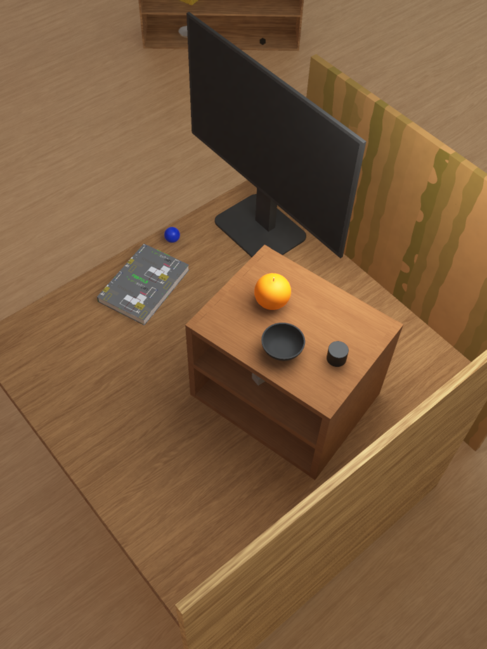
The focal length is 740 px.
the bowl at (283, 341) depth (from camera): 1.5 meters.
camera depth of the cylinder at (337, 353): 1.4 meters.
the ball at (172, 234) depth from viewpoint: 2 meters.
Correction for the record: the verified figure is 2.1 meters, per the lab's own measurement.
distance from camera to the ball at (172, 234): 2.1 meters.
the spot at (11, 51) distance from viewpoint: 3.8 meters.
